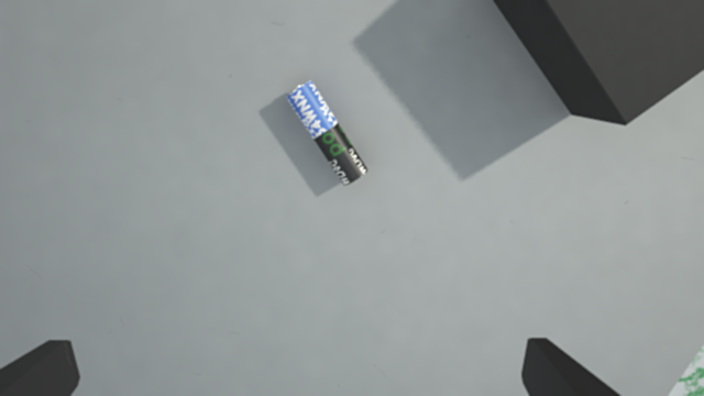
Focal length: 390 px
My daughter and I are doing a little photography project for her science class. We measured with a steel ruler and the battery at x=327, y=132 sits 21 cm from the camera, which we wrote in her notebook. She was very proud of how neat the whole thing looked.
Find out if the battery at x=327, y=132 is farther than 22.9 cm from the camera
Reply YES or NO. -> NO
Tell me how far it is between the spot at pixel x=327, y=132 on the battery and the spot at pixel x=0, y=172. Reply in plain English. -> Straight line: 20.4 cm.
